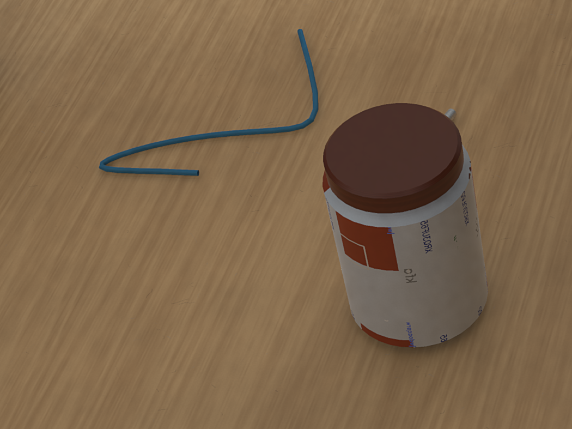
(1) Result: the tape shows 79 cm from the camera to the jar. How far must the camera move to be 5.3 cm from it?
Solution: 73.7 cm
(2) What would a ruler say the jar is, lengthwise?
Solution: 13.2 cm
